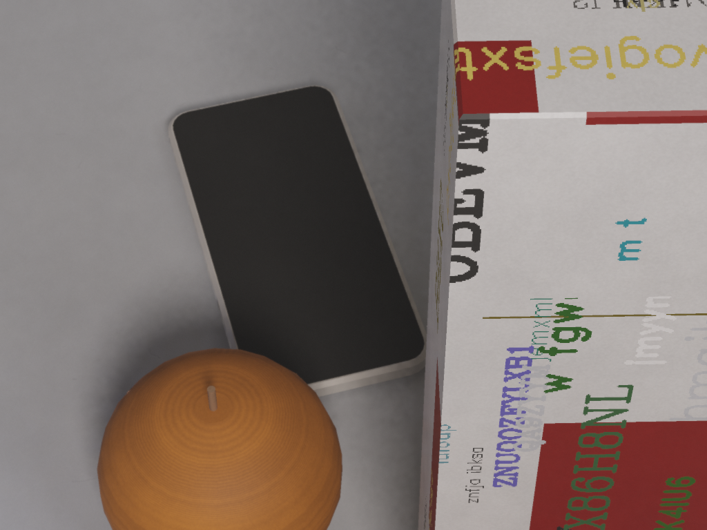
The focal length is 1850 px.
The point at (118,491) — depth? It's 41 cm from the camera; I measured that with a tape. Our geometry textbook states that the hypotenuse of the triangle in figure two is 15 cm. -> 41 cm
